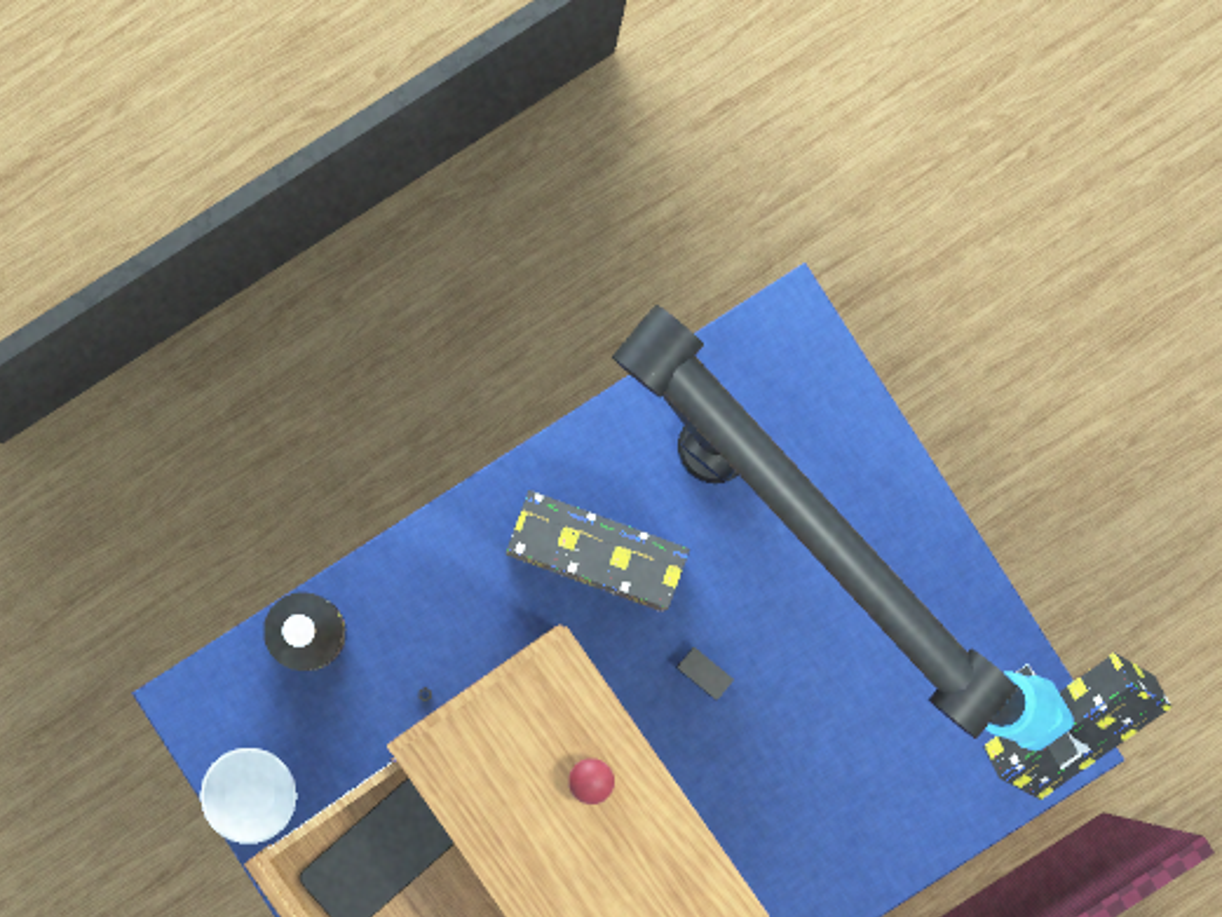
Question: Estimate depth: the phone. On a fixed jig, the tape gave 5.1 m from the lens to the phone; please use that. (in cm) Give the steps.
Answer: Depth: about 510.0 cm (as stated)
Answer: 510.0 cm
